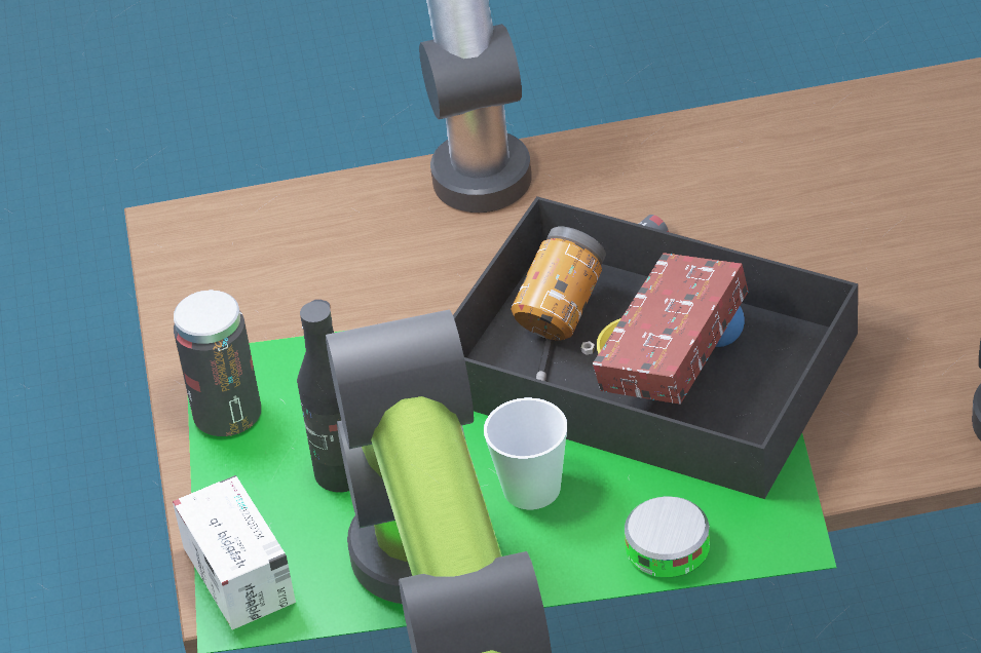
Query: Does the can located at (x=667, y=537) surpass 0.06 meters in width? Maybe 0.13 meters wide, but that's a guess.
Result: Yes
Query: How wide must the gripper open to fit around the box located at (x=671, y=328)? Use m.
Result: 0.1
